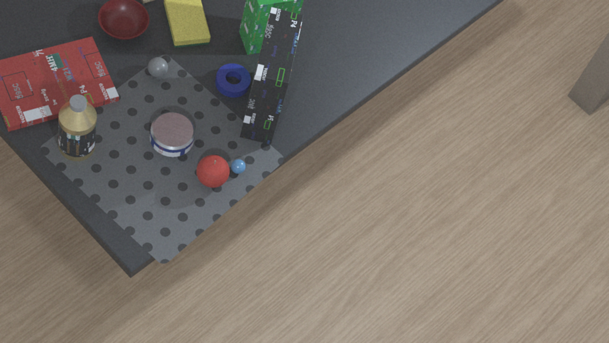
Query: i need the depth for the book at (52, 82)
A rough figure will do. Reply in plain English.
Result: Approximately 2.3 m.
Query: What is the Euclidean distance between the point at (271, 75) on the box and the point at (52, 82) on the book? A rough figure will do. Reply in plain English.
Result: About 0.5 m.
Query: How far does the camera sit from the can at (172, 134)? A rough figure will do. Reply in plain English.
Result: It's roughly 2.3 m from the lens.
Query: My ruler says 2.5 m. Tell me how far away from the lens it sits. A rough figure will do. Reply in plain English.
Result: That's 2.5 m.
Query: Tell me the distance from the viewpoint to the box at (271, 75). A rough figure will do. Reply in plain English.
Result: The depth is 2.4 m.
